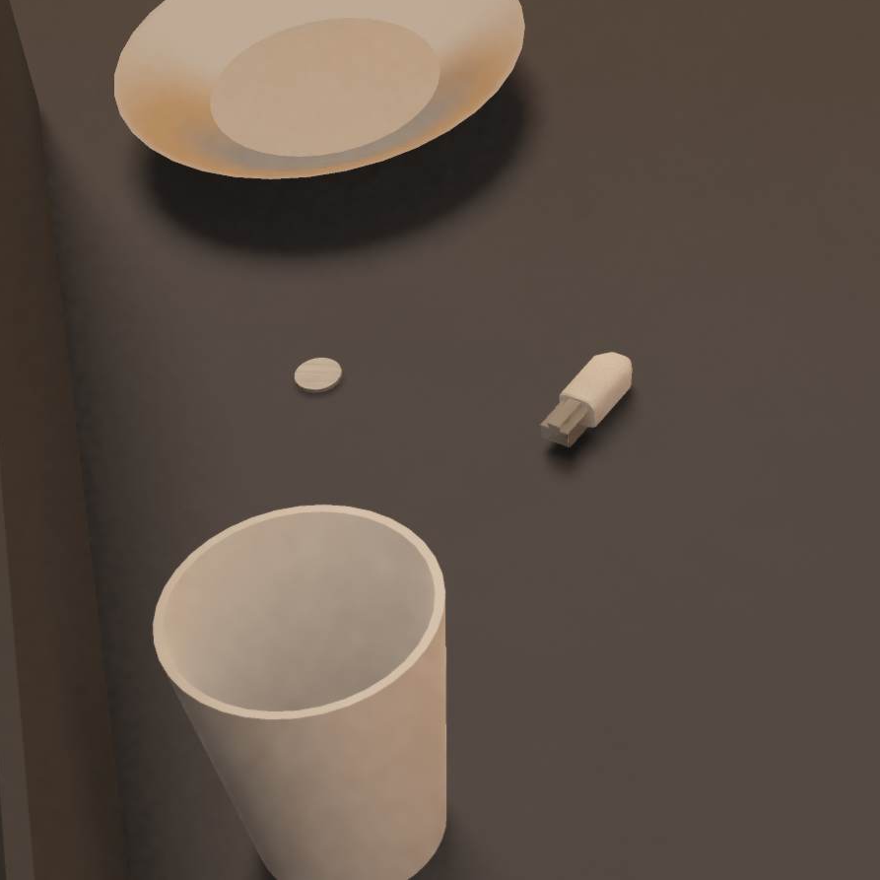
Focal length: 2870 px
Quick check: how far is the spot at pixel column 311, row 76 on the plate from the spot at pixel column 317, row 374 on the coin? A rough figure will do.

Approx. 19 centimeters.

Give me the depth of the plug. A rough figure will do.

Approx. 103 centimeters.

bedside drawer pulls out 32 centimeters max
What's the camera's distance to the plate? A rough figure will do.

Approx. 123 centimeters.

